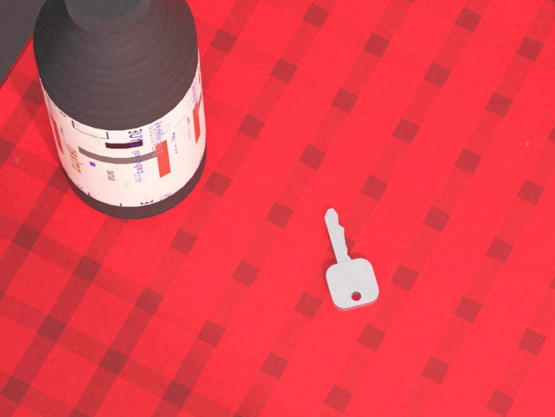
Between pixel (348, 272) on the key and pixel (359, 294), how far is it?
about 1 cm

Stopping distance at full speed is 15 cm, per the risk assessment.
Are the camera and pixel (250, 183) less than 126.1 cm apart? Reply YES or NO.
YES

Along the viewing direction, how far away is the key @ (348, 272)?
about 91.8 cm

